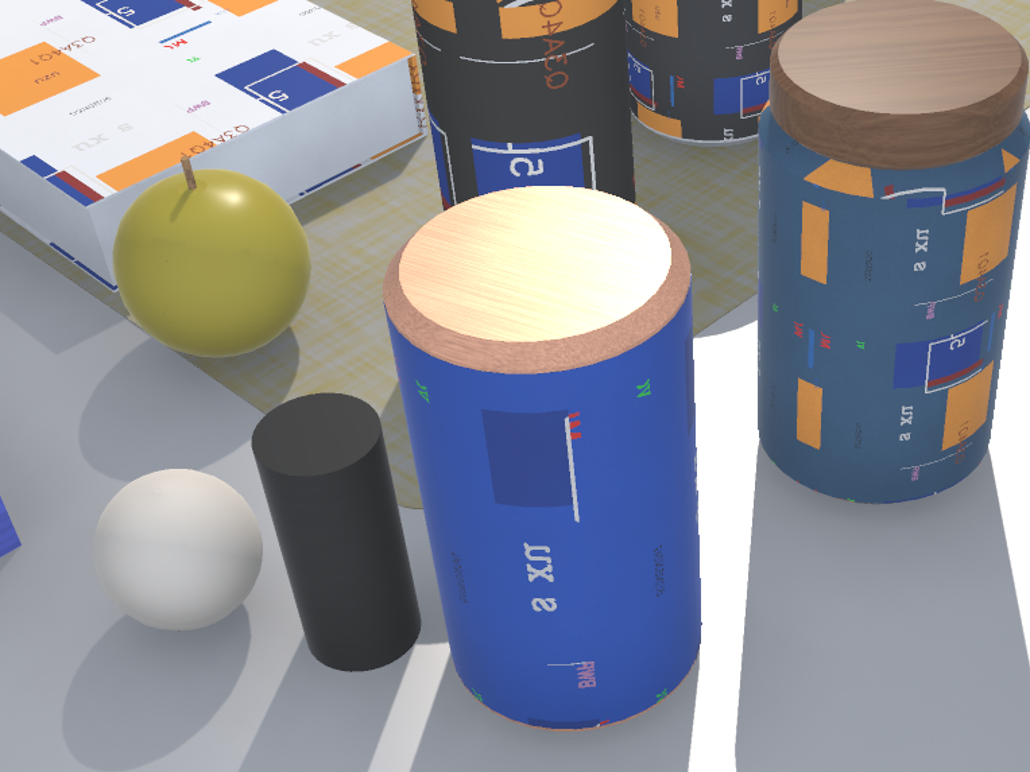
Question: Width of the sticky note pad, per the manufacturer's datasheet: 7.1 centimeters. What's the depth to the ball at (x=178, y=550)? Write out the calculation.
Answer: Actual size ~ 4.1 cm
Edges: (93, 549), (262, 549)
Size in pixels = 262 - 93 = 169 px
Focal length ~ 1630 px
Distance = focal length * actual size / size in pixels = 1630 * 4.1 / 169 = 39.5 cm
